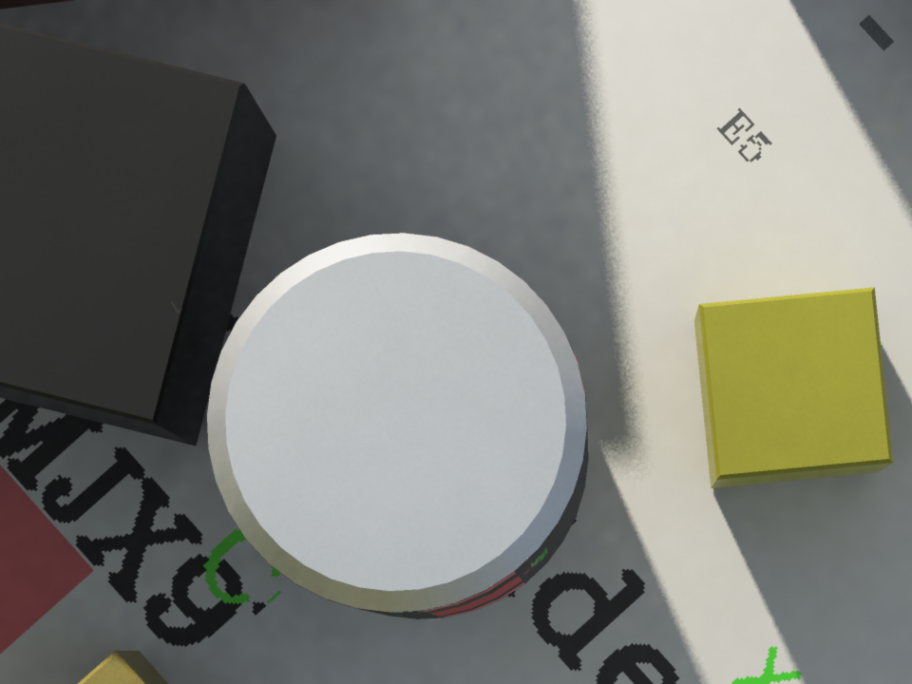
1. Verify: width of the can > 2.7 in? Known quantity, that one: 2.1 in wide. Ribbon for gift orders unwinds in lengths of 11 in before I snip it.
No.
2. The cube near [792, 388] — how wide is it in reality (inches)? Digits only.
1.1
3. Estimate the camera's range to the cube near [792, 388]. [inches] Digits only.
20.6
